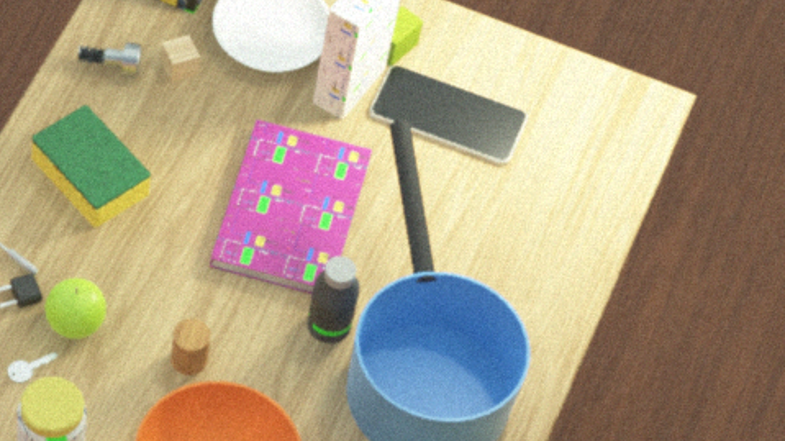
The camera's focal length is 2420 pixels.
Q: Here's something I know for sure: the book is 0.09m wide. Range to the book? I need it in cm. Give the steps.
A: Actual size: about 9.0 cm, as given
Endpoints: (234, 191), (350, 226)
Size in the image = sqrt((350 - 234)^2 + (226 - 191)^2) = 121 px
Depth = focal length * actual size / size in the image = 2420 * 9.0 / 121 = 180.0 cm
